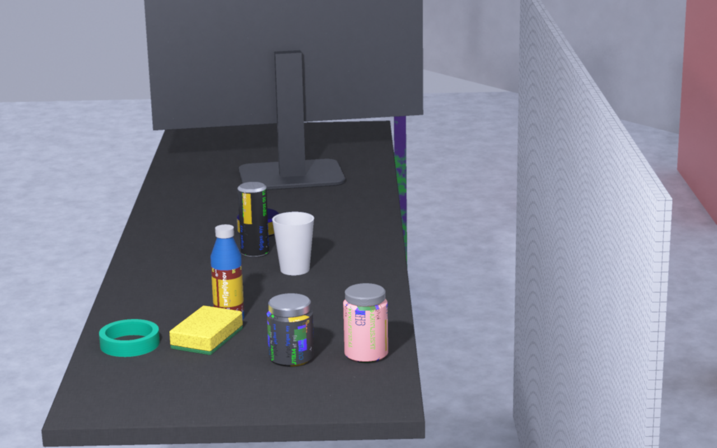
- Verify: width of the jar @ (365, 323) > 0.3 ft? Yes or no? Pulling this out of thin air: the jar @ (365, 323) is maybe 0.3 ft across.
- No.
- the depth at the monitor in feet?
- Looks like 10.2 ft.
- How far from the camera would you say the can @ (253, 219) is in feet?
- Roughly 8.9 ft.
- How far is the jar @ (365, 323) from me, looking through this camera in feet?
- That's 7.5 ft.
